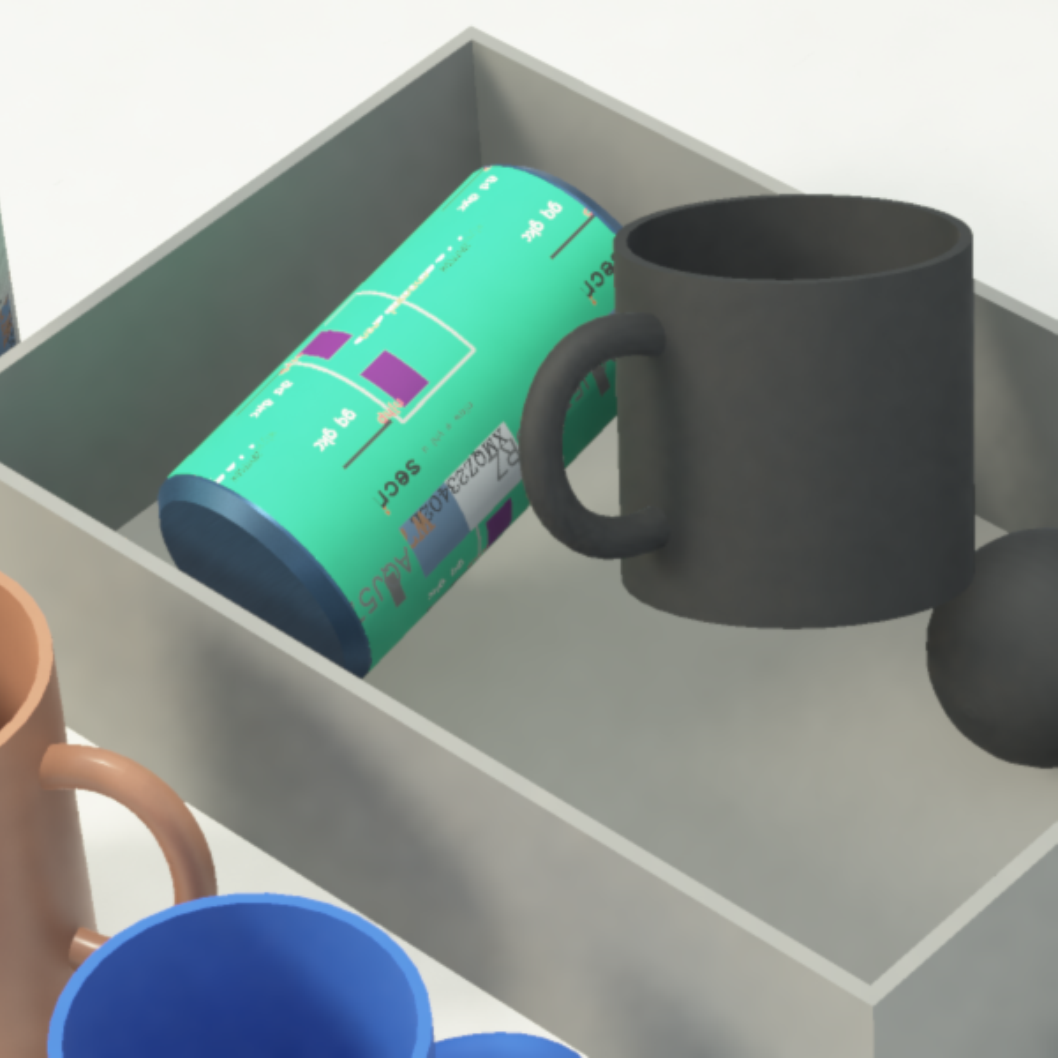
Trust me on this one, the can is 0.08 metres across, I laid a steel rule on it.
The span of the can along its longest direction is 0.16 metres.
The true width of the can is 0.08 metres.
